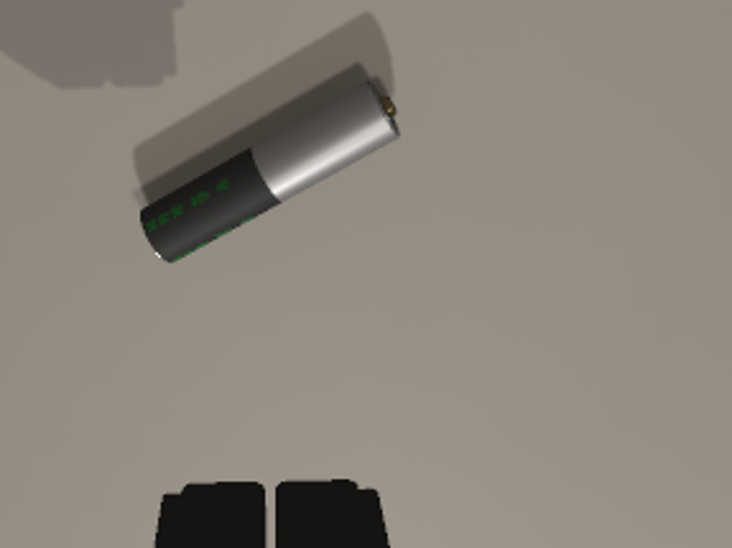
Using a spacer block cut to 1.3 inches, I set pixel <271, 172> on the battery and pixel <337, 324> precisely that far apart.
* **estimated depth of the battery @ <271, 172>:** 6.3 inches
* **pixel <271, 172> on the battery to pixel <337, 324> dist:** 1.3 inches
